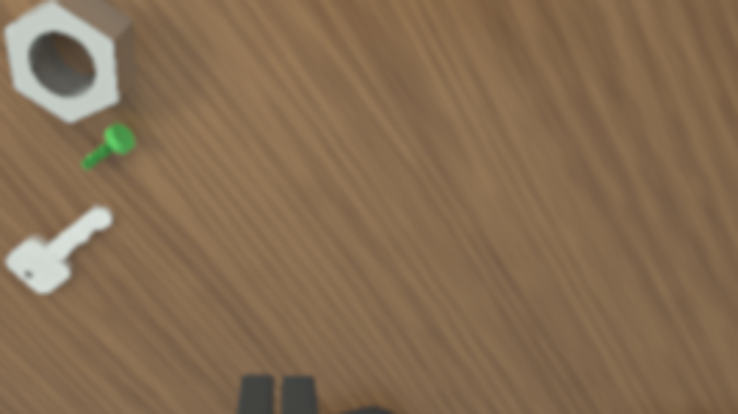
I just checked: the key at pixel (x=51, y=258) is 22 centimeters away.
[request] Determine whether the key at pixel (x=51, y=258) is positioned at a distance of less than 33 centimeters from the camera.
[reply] yes
